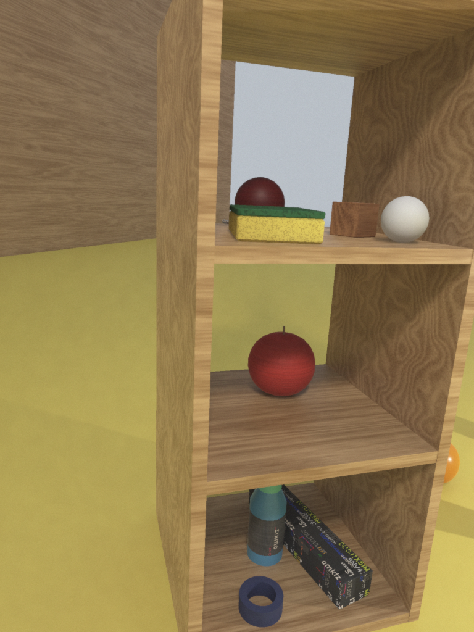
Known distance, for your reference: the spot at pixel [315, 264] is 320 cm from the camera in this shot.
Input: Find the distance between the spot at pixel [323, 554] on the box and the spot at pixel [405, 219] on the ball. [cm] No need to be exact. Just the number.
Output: 39
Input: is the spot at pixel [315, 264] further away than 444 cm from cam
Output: No
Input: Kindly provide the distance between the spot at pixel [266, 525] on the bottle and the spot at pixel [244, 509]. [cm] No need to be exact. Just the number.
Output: 12
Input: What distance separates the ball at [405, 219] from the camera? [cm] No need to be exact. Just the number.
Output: 41
